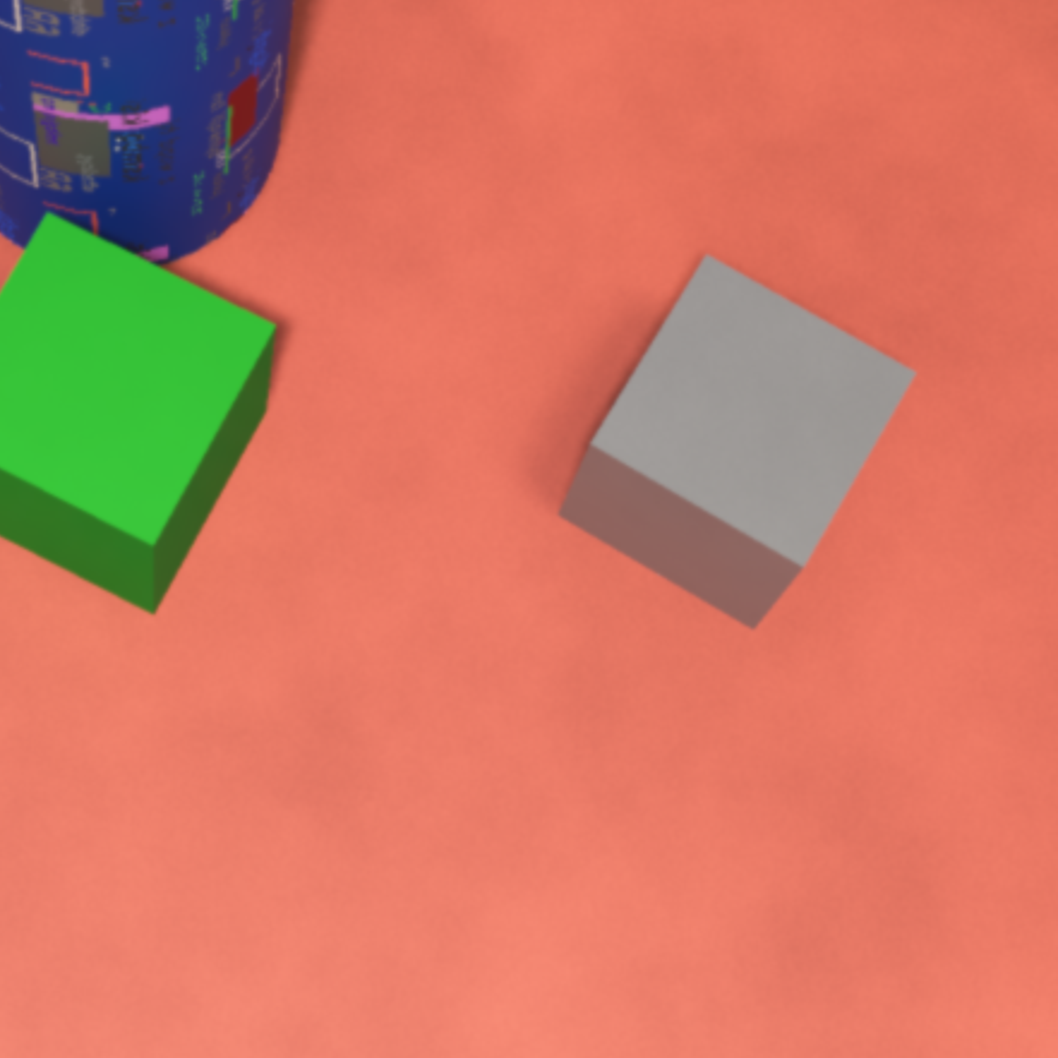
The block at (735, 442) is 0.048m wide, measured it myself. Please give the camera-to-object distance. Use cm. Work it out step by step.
Real span = 4.8 cm (as stated)
Edge pixels: (629, 381), (839, 503)
Span in the image = sqrt((839 - 629)^2 + (503 - 381)^2) = 243 px
Focal length: about 2730 px
Distance = focal length * real span / span in the image = 2730 * 4.8 / 243 = 53.9 cm
